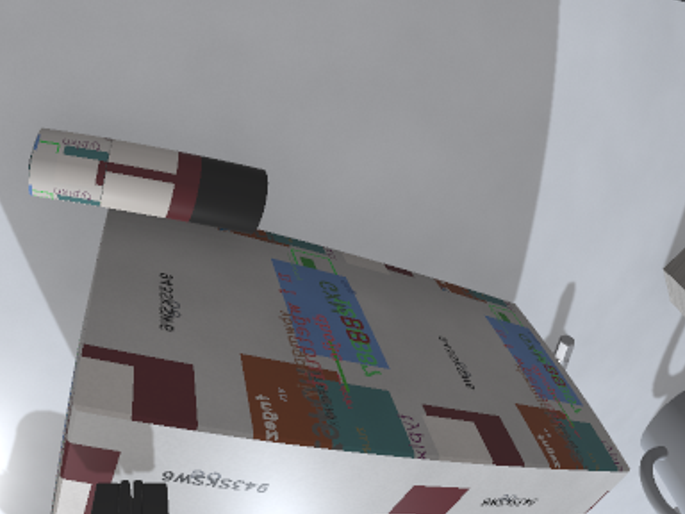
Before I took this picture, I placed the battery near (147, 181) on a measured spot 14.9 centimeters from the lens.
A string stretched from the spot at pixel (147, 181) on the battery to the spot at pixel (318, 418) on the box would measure 8.4 centimeters.
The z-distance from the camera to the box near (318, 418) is 11.8 centimeters.
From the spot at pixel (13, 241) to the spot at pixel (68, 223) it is 2.2 centimeters.
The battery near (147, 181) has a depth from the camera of 14.9 centimeters.
